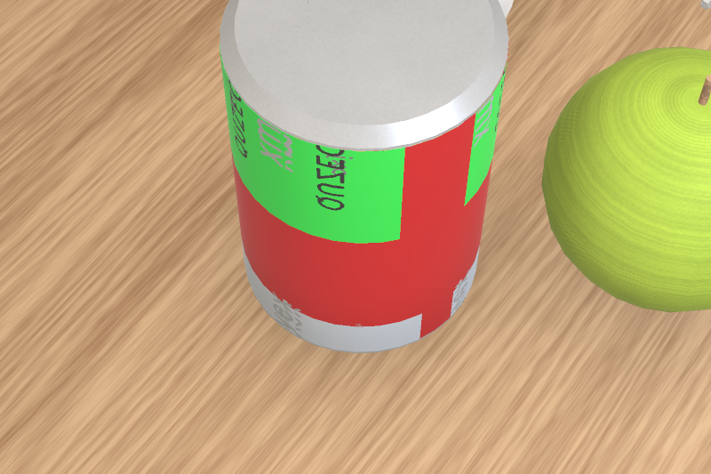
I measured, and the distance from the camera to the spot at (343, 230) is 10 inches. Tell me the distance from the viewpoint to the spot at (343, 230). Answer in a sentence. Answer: That's 10 inches.
